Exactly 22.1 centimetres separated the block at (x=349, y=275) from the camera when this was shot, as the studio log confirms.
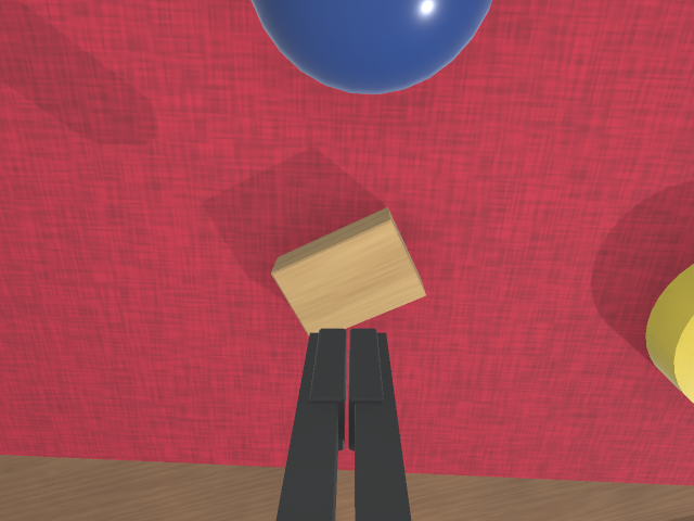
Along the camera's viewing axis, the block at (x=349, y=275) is 22.1 centimetres out.
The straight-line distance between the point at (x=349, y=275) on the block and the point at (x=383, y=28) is 11.9 centimetres.
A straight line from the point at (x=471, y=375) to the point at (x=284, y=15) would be 21.9 centimetres long.
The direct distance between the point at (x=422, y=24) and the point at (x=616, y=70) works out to 12.7 centimetres.
